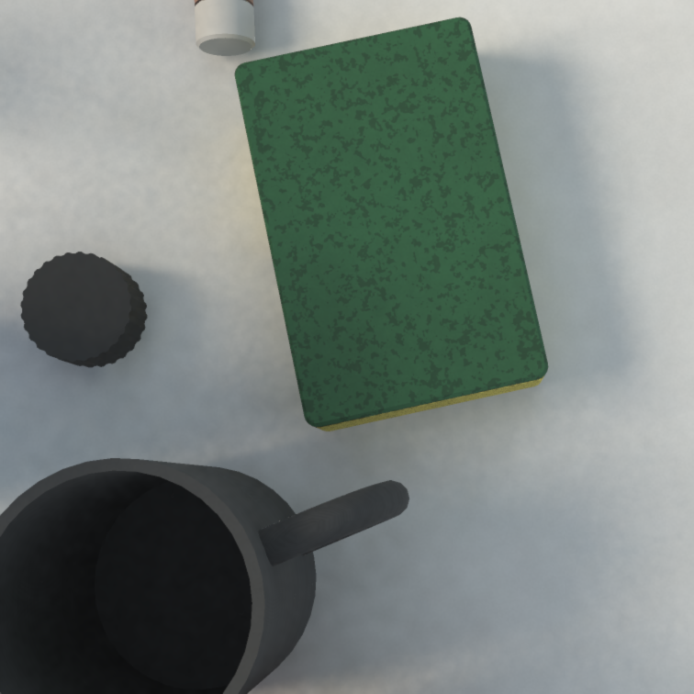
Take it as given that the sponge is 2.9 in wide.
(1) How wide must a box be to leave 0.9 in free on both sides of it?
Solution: 4.7 in
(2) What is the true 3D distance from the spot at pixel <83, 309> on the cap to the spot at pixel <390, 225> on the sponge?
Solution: around 3.9 in
